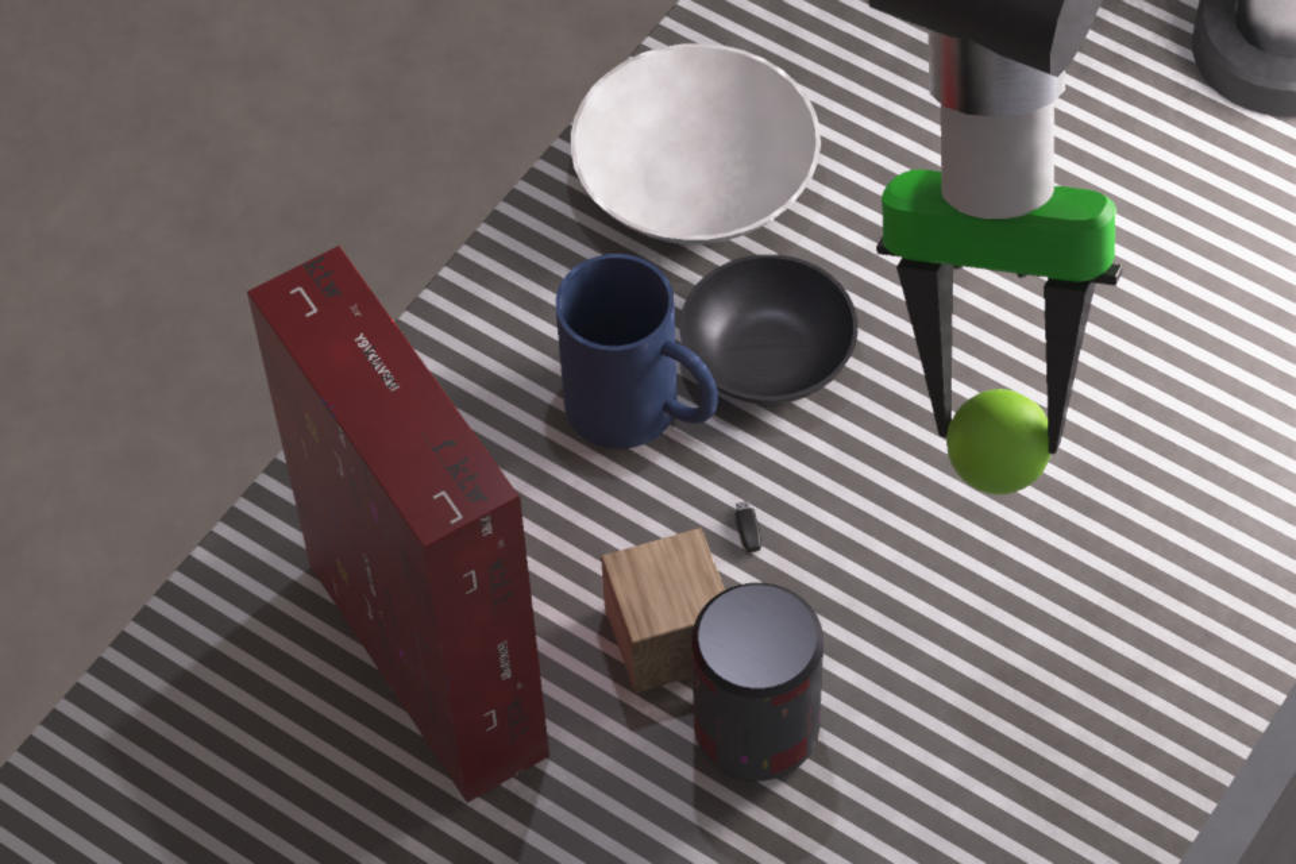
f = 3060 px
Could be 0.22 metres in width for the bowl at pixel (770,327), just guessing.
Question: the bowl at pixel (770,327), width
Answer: About 0.1 metres across.

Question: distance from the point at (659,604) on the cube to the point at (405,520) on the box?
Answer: Somewhere around 0.27 metres.

